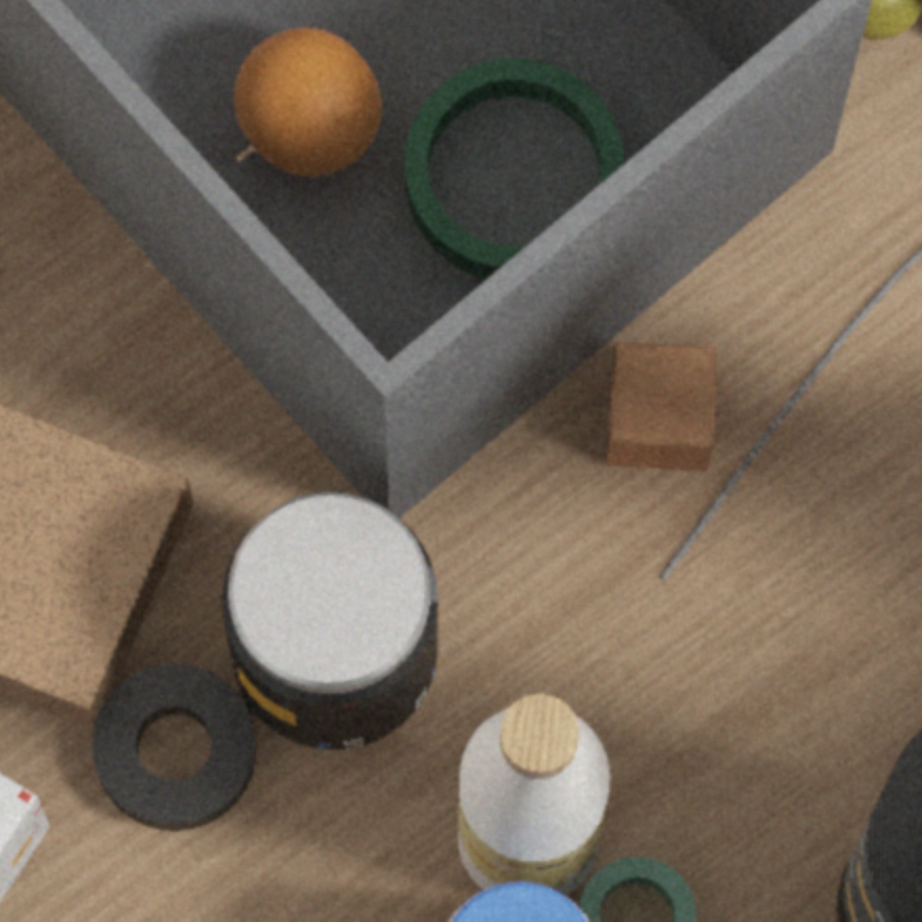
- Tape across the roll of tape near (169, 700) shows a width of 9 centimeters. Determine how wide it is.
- 9 centimeters.
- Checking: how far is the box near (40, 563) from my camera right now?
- 279 centimeters.
